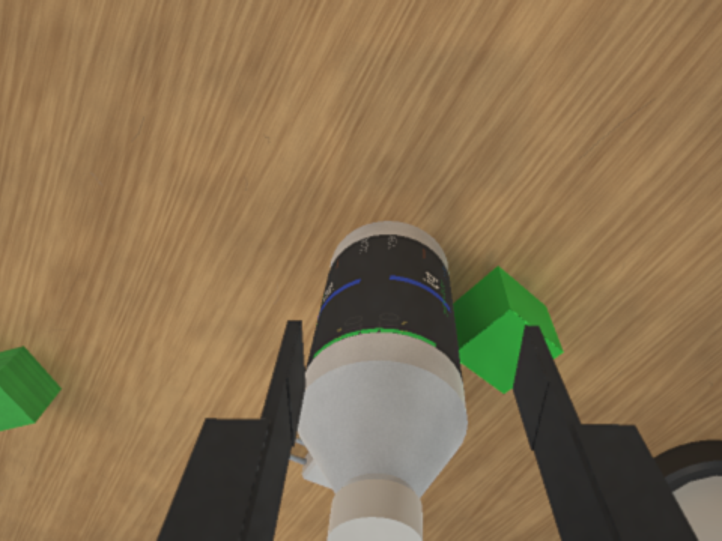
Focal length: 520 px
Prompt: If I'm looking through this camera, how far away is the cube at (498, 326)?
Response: I'd say 10.2in.

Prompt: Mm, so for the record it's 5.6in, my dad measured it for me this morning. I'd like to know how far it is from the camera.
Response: 5.6in.

